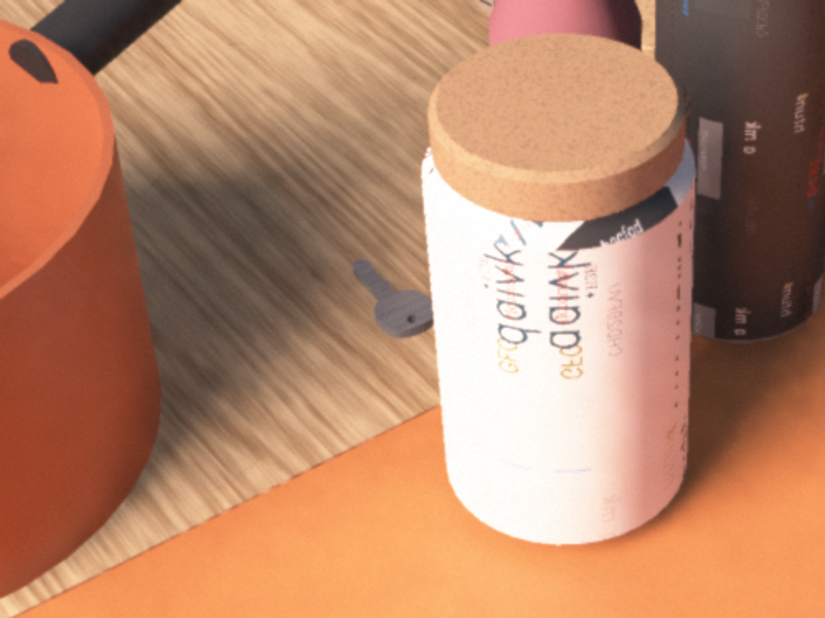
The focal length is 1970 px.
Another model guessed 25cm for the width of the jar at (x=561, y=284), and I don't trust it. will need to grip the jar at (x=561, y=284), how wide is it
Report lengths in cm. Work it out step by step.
Distance ≈ 50.1 cm
Opposite edges: (433, 288), (690, 288)
Span in pixels = 690 - 433 = 257 px
Actual span = distance × span in pixels / focal length = 50.1 × 257 / 1970 = 6.5 cm
